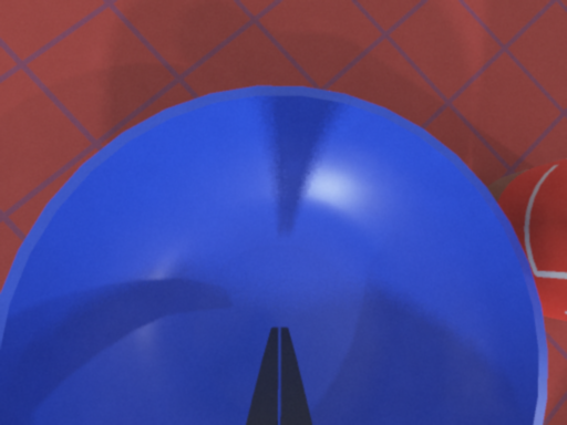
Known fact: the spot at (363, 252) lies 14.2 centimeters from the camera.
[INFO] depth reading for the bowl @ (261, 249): 13.9 centimeters
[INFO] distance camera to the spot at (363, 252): 14.2 centimeters
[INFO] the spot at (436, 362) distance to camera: 13 centimeters
